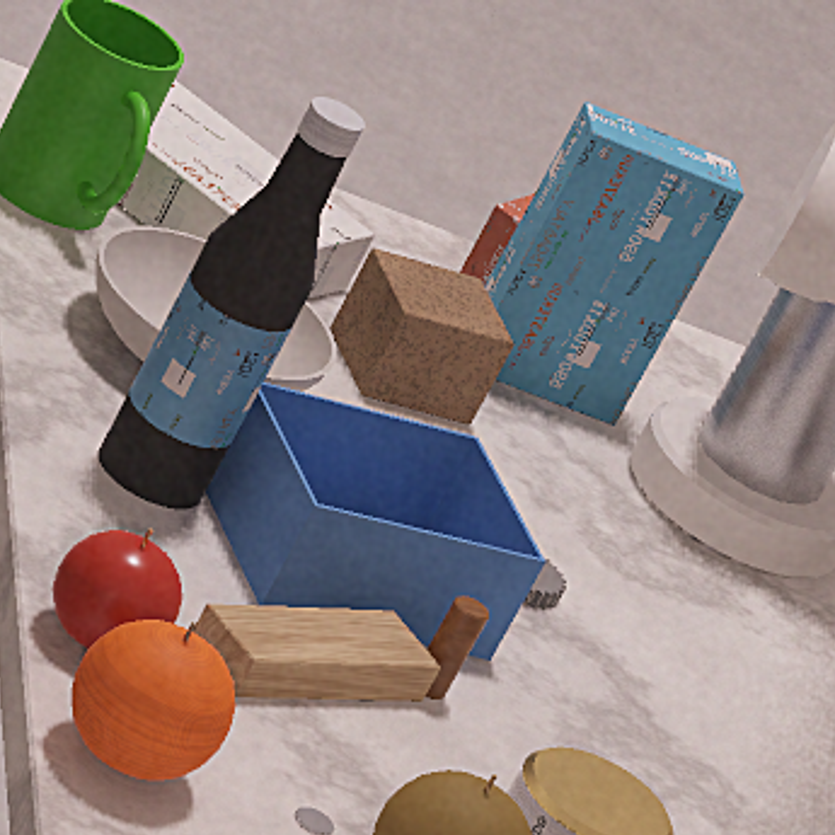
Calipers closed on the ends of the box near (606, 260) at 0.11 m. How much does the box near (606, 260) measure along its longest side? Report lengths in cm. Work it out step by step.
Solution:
Actual size ≈ 11.0 cm, as given
Answer: 11.0 cm
